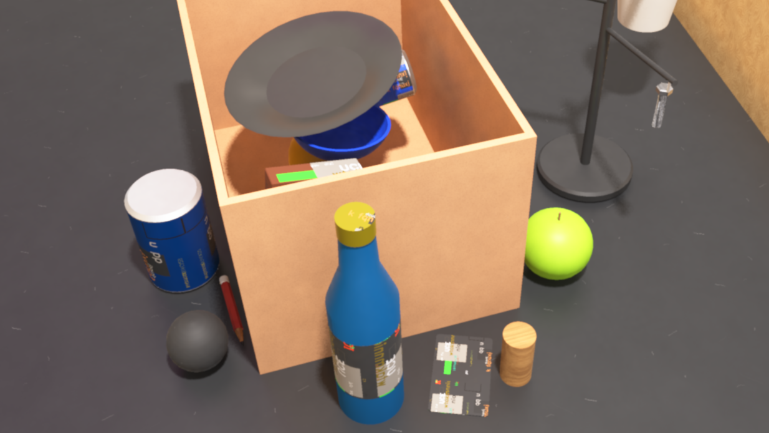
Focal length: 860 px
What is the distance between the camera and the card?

~798 mm

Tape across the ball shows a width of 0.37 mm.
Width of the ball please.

0.37 mm can't be right. It looks like about 55 mm.

